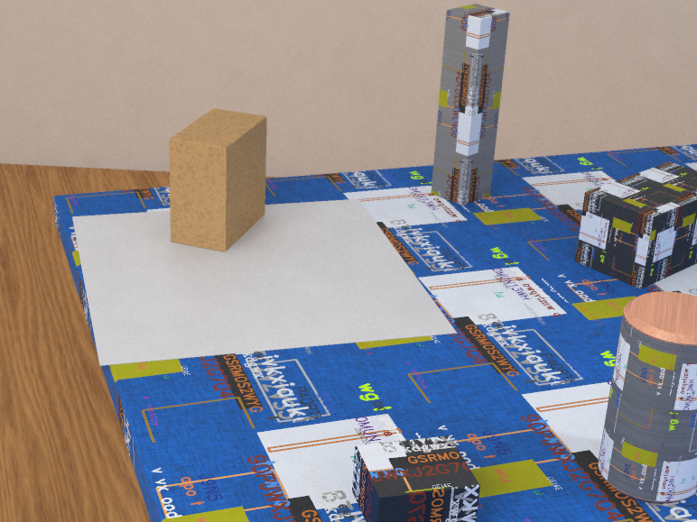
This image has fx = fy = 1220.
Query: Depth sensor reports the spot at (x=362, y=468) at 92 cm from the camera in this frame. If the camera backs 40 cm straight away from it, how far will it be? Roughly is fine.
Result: That would be 132 cm.
